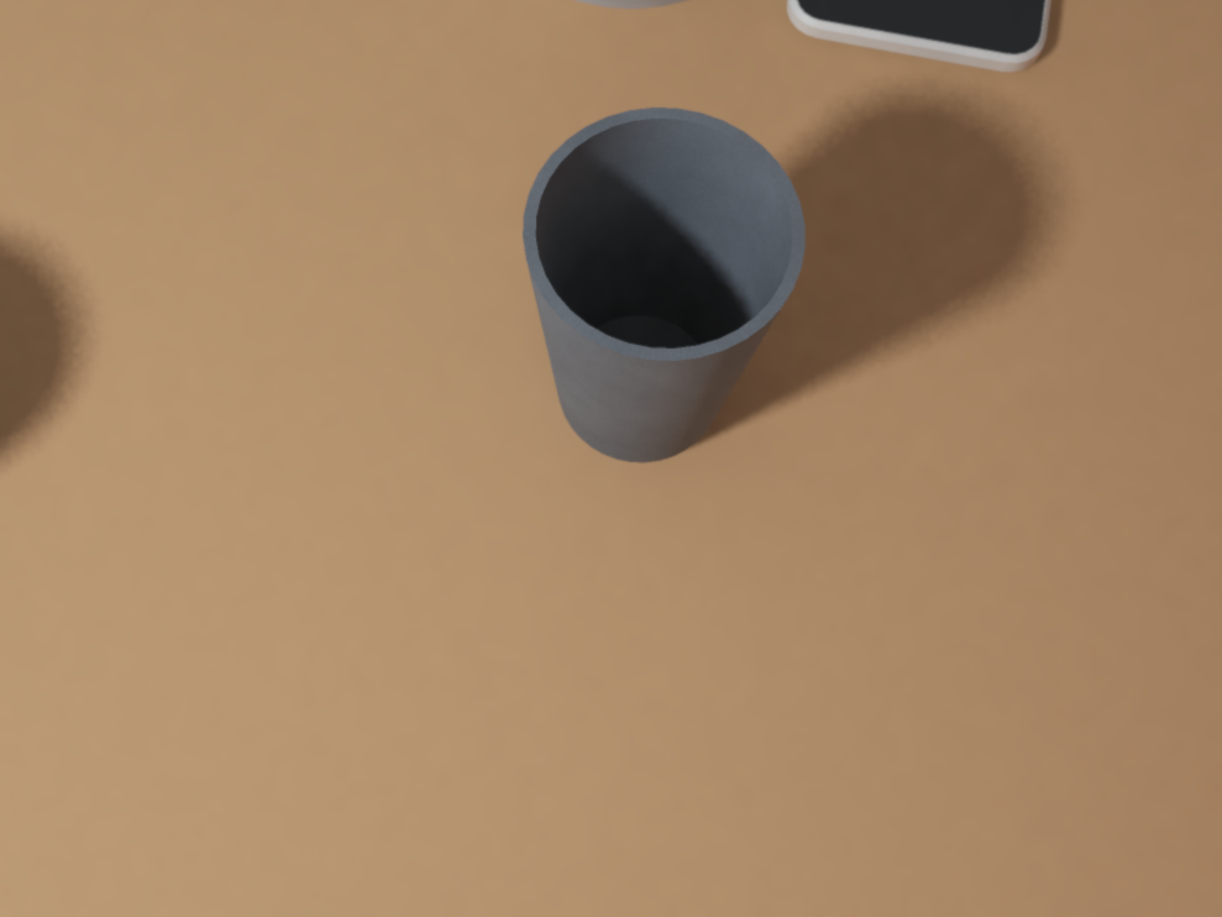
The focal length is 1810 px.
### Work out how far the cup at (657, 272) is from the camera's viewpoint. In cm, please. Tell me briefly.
Roughly 49 cm.

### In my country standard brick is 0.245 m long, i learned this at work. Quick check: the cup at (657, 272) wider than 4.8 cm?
Yep.

